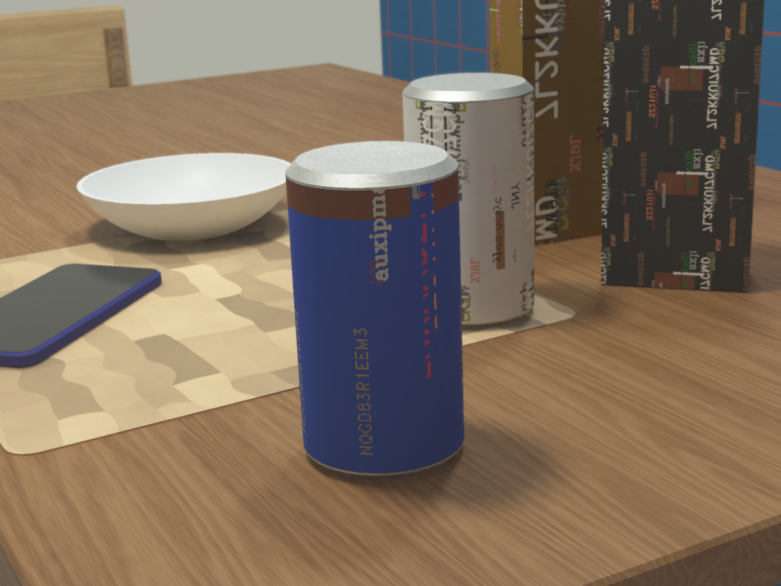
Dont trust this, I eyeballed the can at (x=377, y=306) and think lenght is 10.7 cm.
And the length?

13.3 cm

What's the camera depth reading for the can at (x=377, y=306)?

46.4 cm

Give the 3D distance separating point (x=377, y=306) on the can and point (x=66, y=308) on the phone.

27.2 cm

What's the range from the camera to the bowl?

90.3 cm

